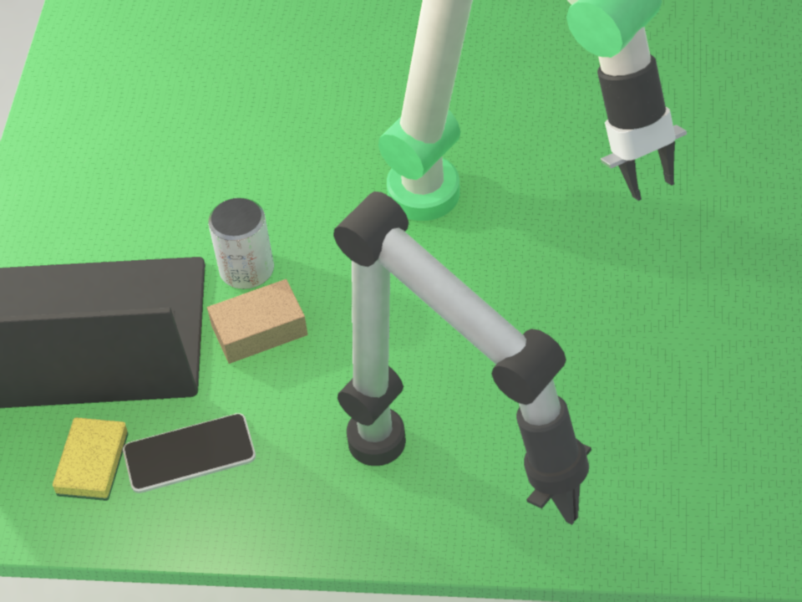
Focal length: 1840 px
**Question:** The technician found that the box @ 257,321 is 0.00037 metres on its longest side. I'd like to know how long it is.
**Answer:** I think there's been a mix-up: it looks like 0.11 metres, not 0.00037 metres.

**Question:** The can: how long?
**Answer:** 0.12 metres

